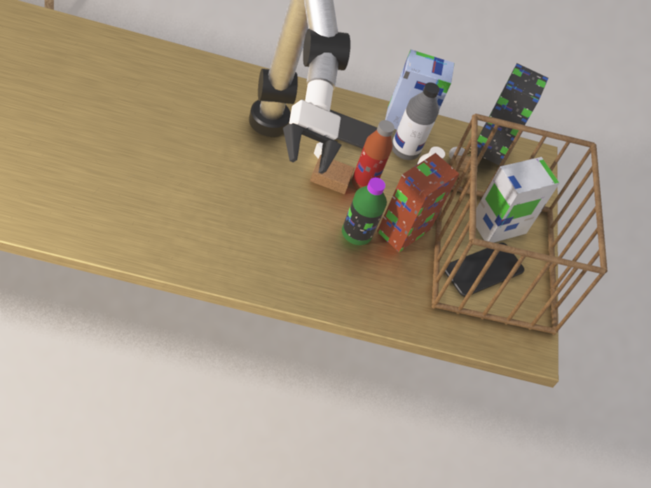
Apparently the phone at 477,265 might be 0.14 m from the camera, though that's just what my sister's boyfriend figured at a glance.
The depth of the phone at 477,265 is 1.83 m.
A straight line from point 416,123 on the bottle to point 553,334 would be 0.49 m long.
